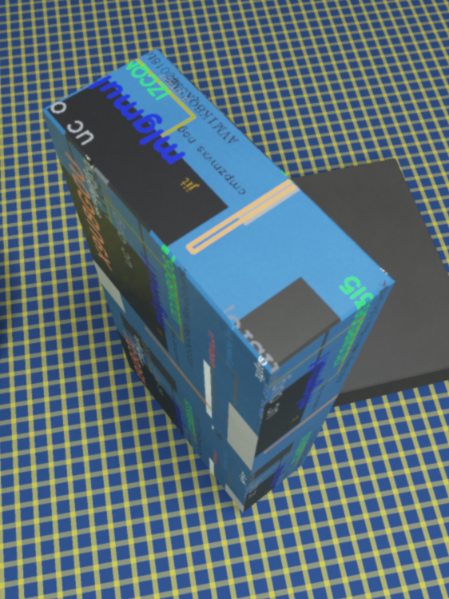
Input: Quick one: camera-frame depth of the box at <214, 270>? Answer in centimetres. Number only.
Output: 14.1
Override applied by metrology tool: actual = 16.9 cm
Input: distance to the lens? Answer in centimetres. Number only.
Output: 16.9
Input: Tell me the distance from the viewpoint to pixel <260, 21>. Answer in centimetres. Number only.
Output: 52
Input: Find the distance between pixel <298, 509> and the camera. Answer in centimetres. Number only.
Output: 34
